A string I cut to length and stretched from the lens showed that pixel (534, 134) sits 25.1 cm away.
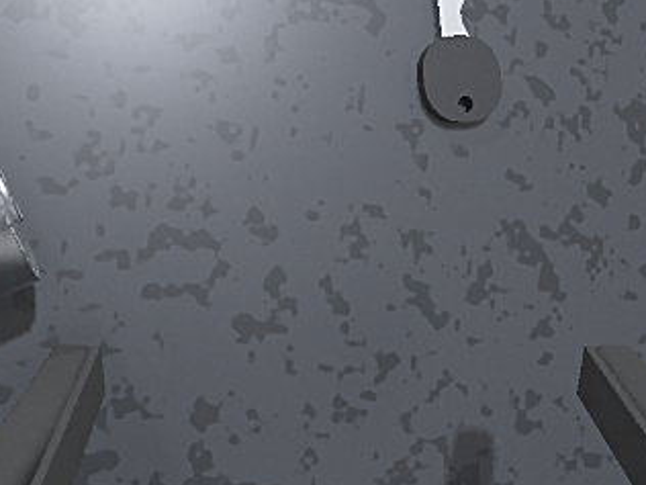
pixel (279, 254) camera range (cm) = 22
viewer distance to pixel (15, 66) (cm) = 19.4
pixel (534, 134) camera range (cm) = 25.1
